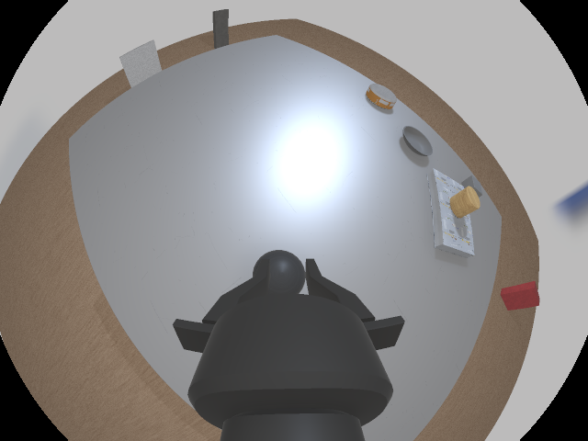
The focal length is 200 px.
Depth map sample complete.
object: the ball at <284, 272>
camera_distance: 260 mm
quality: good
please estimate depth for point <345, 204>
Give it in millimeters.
411
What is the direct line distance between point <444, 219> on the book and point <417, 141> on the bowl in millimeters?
302
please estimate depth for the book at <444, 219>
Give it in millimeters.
411
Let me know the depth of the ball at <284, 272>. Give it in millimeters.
260
